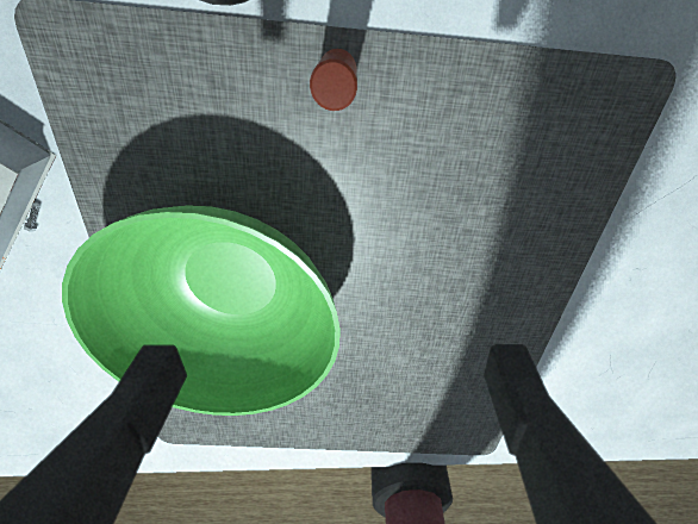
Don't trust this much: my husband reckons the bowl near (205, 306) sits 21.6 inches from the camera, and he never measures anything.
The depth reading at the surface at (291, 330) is 11.3 inches.
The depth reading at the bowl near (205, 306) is 11.5 inches.
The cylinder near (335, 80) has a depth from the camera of 6.3 inches.
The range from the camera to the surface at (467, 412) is 14.4 inches.
